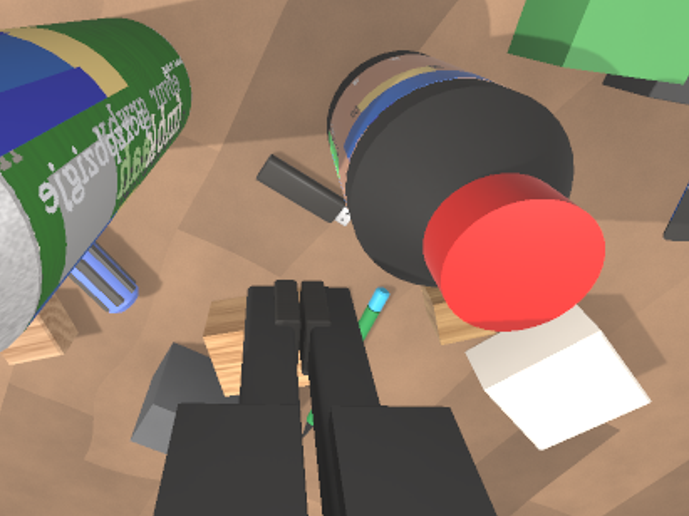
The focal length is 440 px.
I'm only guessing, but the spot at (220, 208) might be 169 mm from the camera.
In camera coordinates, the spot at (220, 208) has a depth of 199 mm.
